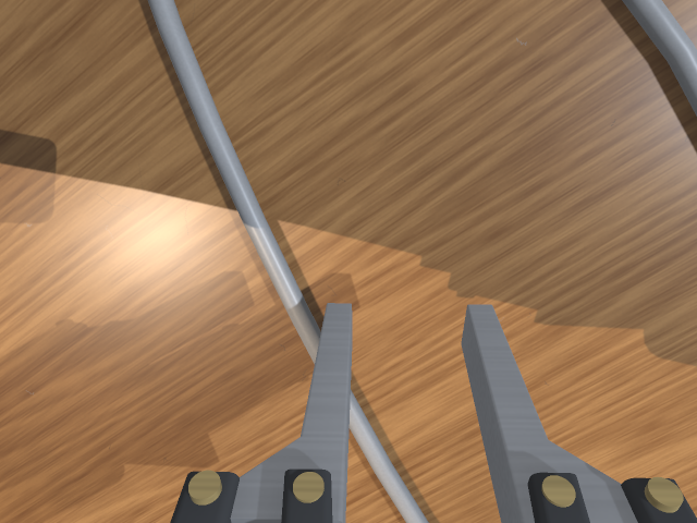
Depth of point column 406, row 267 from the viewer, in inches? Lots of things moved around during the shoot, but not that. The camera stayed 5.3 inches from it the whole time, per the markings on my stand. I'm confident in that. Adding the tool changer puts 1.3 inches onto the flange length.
5.3 inches
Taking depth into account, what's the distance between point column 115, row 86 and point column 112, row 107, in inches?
0.2 inches
